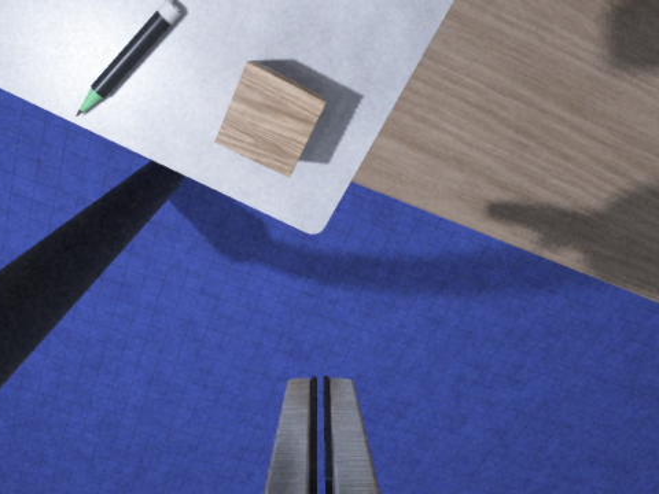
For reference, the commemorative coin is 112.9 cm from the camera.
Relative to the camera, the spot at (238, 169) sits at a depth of 34.9 cm.
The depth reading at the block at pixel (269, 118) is 28.2 cm.
